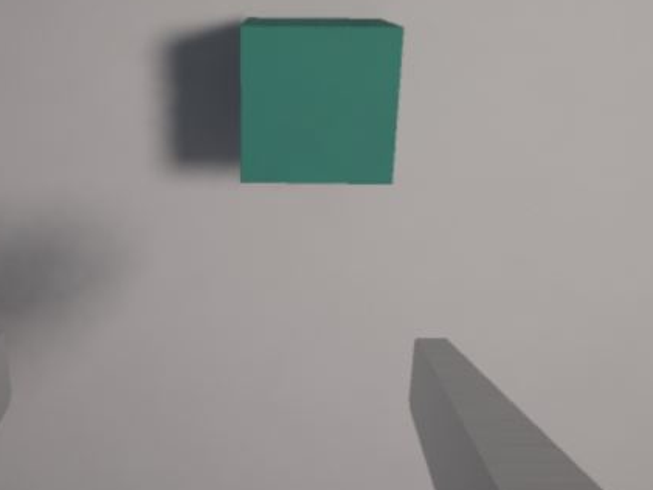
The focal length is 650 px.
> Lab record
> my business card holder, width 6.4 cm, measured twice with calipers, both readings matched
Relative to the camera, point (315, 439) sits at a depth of 34.3 cm.
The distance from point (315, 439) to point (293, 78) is 20.1 cm.
